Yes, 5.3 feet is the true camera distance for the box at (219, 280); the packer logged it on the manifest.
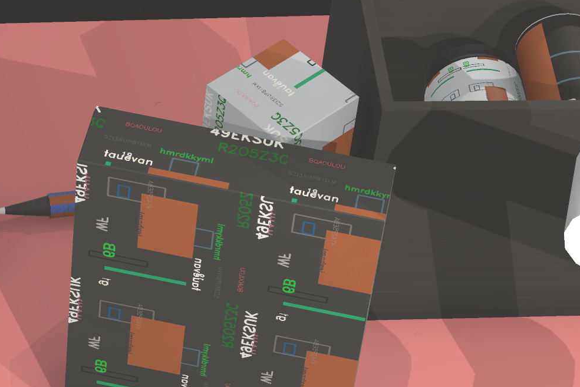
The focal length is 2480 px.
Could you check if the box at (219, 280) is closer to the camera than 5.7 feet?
Yes

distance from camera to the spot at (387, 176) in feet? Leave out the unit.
5.2

